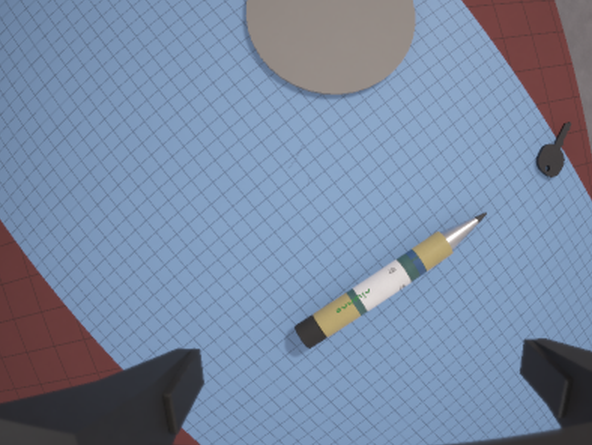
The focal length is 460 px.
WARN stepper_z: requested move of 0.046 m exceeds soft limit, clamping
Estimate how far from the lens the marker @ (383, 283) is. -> approx. 0.255 m
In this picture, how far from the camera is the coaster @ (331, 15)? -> approx. 0.247 m
